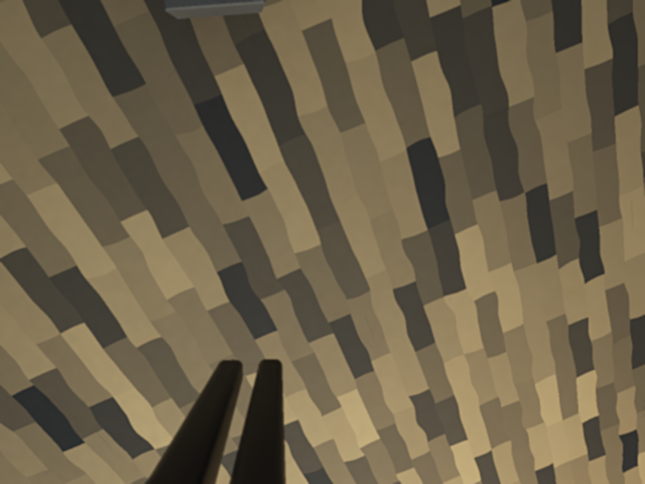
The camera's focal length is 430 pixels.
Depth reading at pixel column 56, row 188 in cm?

19.9 cm

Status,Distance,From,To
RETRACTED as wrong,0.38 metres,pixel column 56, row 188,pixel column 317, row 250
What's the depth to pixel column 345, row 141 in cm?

21.4 cm

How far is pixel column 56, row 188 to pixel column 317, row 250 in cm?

12.8 cm

